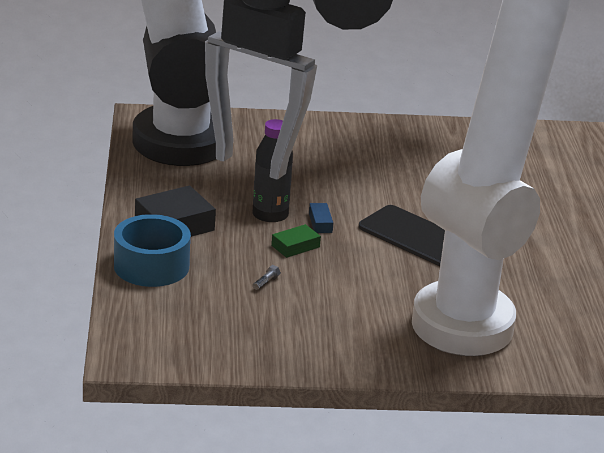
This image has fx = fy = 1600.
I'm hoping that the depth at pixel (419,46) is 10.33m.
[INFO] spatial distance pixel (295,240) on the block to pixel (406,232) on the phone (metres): 0.16
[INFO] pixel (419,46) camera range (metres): 4.84
